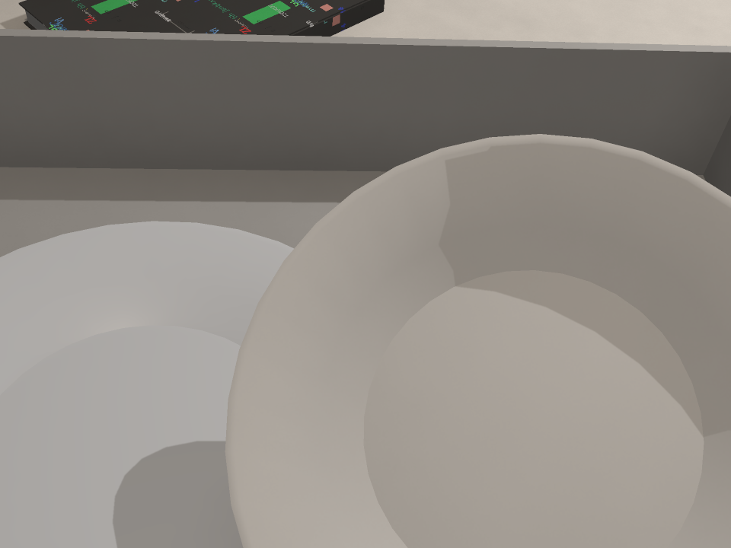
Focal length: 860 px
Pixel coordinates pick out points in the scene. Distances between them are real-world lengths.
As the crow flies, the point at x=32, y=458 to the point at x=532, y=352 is 0.178 meters.
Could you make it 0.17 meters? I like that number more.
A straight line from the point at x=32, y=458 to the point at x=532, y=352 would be 0.178 meters long.
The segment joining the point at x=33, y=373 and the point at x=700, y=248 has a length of 0.242 meters.
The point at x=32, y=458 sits 0.304 meters from the camera.
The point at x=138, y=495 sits 0.297 meters from the camera.
